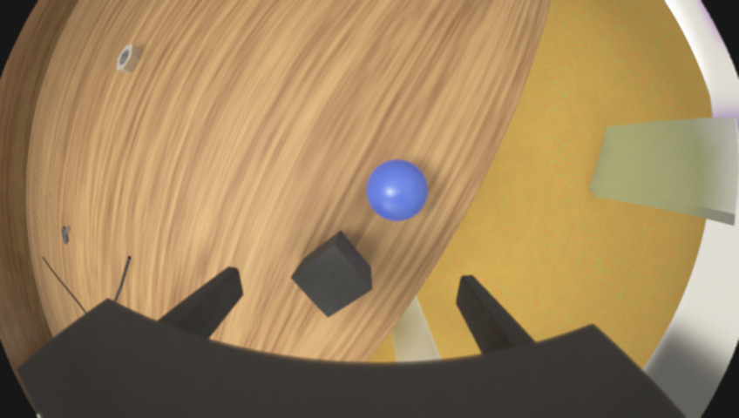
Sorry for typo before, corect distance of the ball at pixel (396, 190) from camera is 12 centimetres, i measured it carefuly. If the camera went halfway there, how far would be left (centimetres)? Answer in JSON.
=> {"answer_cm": 6}
